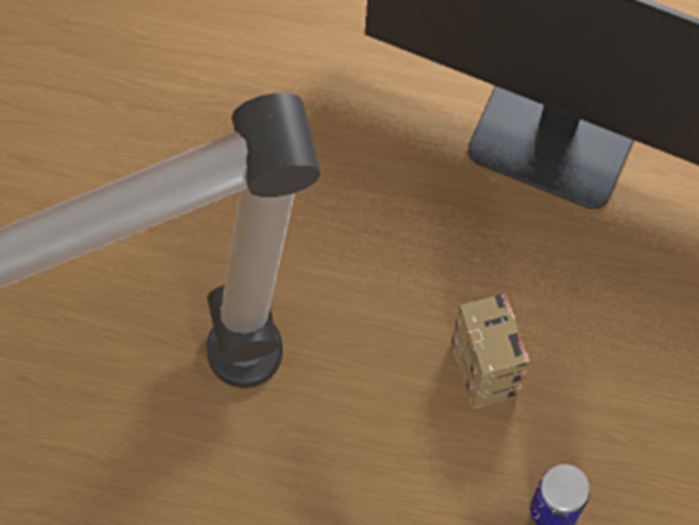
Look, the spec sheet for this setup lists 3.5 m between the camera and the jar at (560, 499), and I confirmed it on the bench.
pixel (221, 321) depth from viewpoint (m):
3.55
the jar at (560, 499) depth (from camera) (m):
3.5
